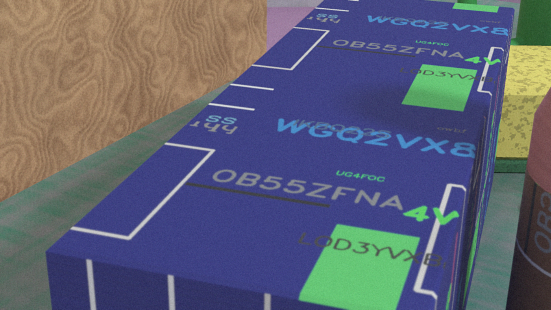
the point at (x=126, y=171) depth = 0.365 meters
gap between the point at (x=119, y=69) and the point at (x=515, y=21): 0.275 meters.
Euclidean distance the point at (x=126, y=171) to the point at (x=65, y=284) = 0.204 meters
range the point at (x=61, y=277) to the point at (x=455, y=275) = 0.087 meters
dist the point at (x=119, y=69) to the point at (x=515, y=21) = 0.275 meters
